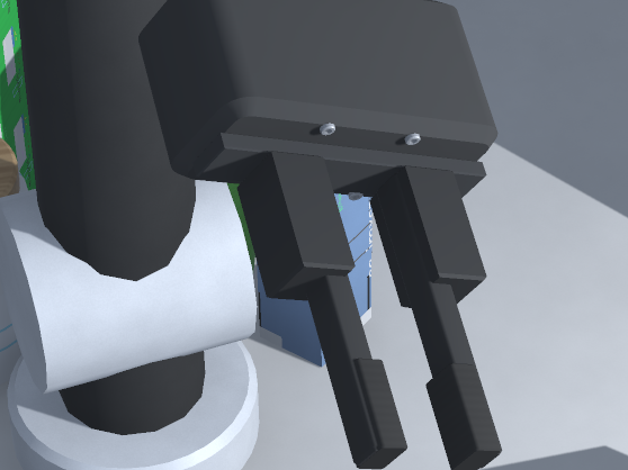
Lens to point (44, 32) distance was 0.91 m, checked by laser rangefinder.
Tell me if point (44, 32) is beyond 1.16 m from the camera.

no

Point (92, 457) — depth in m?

That's 1.05 m.

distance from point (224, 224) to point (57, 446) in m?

It comes to 0.13 m.

